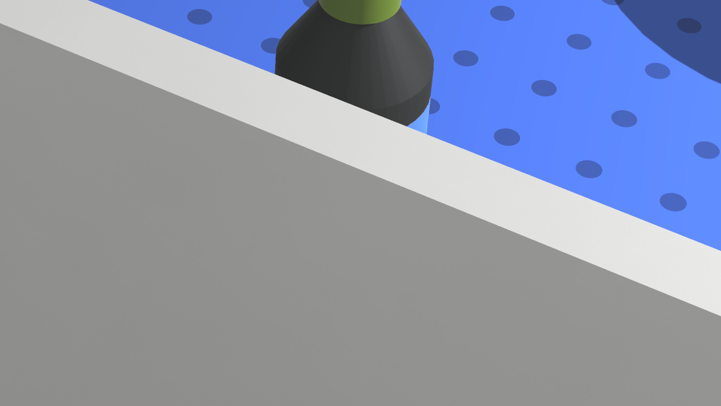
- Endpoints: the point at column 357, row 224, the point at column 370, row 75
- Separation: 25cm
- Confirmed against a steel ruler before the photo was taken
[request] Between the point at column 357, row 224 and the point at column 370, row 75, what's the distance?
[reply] 25cm.
